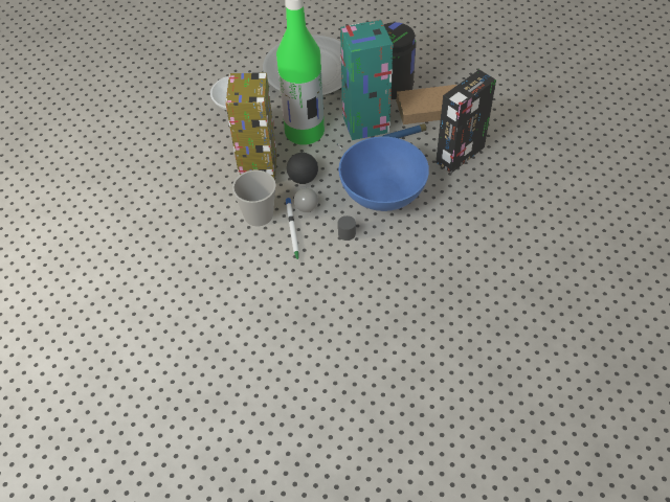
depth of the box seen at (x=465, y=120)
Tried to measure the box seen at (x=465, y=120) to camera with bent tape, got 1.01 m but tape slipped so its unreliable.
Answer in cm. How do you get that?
True size: about 17.3 cm
Edge pixels: (455, 168), (472, 74)
Apparent size = sqrt((472 - 455)^2 + (168 - 74)^2) = 96 px
Focal length: about 790 px
Distance from the camera = focal length * true size / apparent size = 790 * 17.3 / 96 = 142.4 cm
